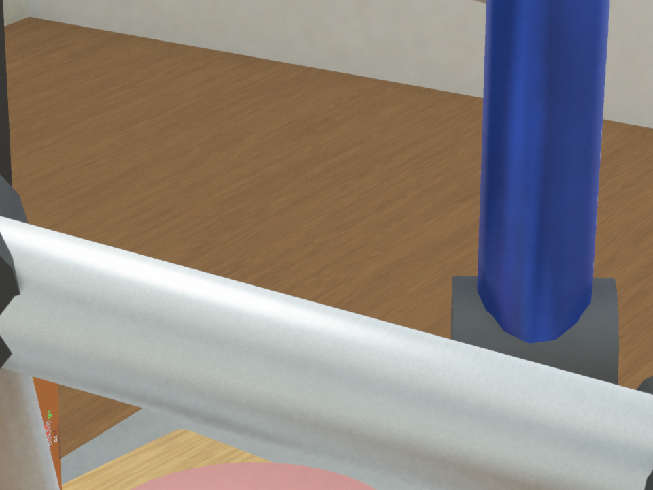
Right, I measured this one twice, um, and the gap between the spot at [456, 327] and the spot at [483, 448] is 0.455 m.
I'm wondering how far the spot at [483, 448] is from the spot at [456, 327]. The Euclidean distance from the spot at [456, 327] to the spot at [483, 448] measures 0.455 m.
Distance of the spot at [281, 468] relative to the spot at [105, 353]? The vector from the spot at [105, 353] to the spot at [281, 468] has a length of 0.524 m.
